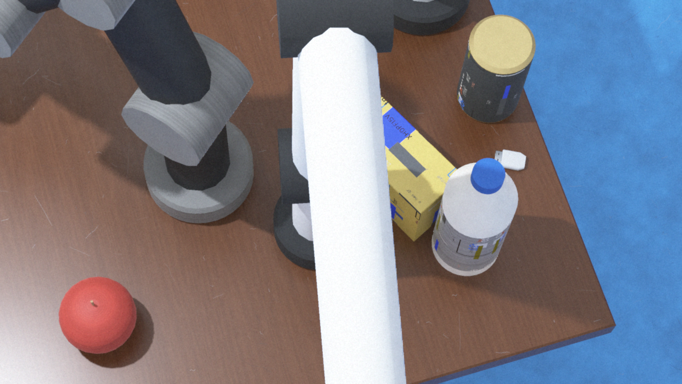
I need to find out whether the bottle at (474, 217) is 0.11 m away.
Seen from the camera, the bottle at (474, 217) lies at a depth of 1.3 m.
